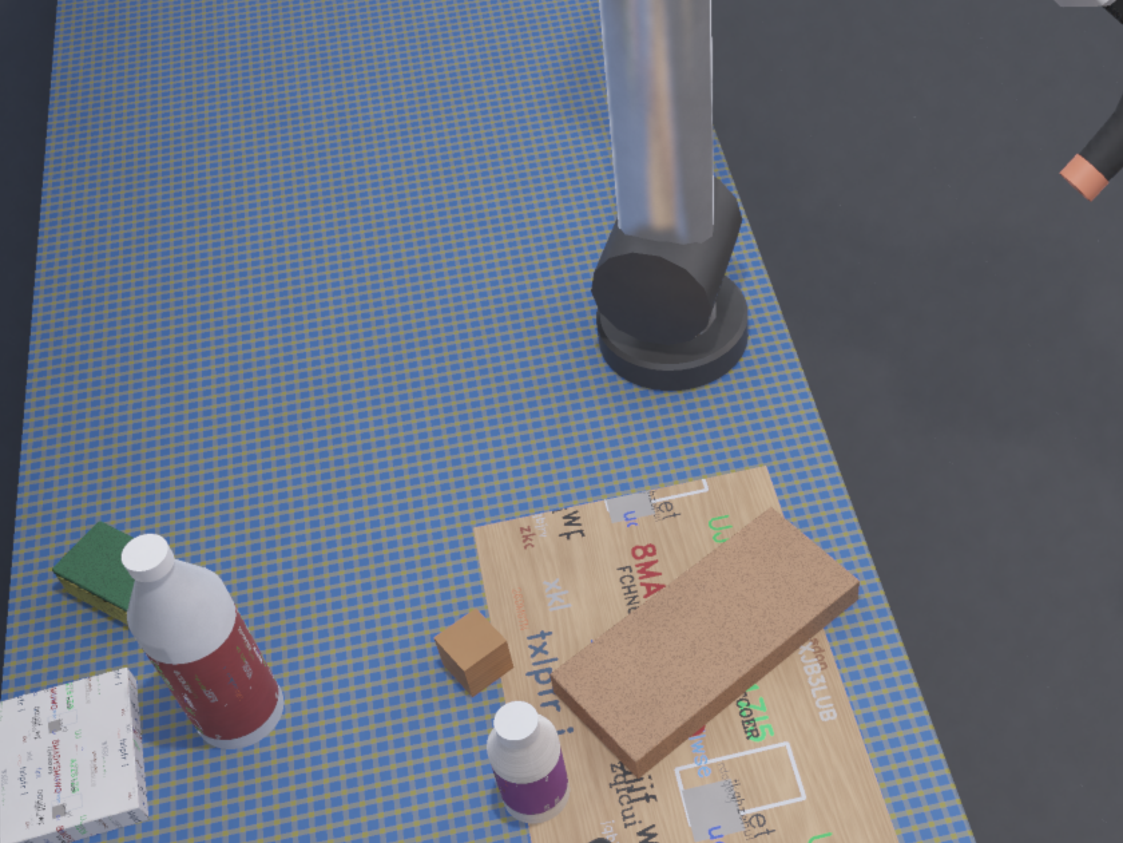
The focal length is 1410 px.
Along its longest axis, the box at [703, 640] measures 0.237 m.
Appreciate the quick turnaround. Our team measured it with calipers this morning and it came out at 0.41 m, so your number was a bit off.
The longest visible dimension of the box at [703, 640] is 0.41 m.
